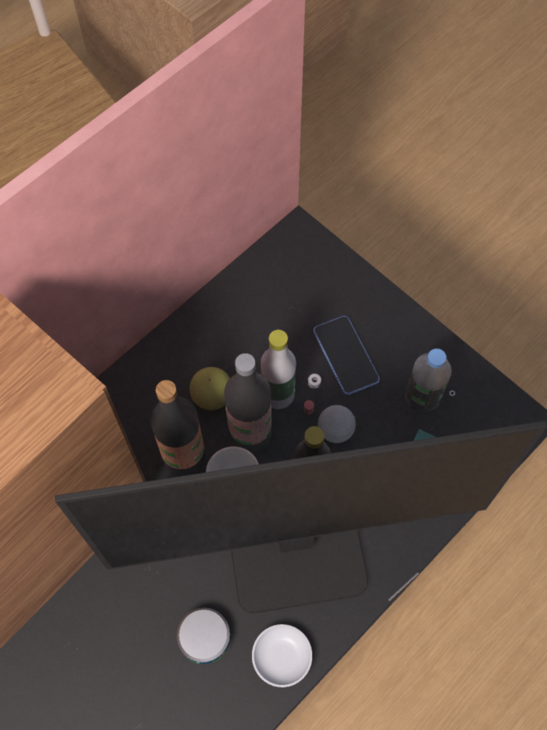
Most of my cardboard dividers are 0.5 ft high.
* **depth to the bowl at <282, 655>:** 5 ft
